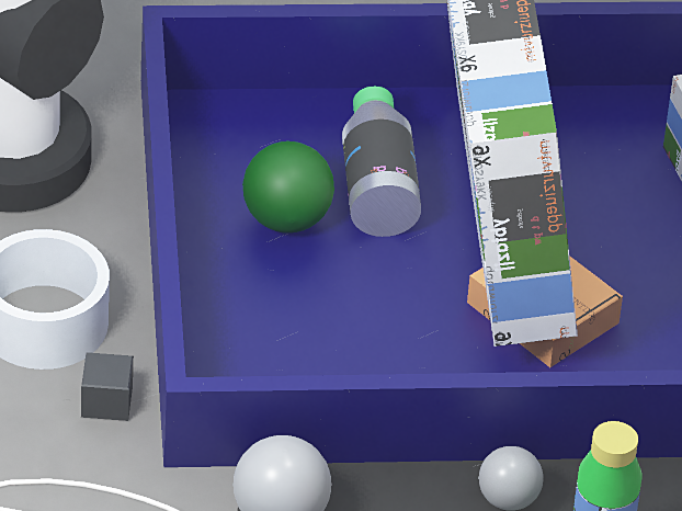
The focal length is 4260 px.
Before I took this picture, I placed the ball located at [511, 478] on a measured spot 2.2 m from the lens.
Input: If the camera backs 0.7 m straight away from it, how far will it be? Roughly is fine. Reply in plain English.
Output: Going by the figure you gave, it's 2.9 m.
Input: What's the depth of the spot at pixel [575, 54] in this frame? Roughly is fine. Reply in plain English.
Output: Along the camera's viewing axis, the spot at pixel [575, 54] is 2.4 m out.
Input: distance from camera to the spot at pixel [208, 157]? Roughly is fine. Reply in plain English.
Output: The spot at pixel [208, 157] is at a depth of 2.4 m.
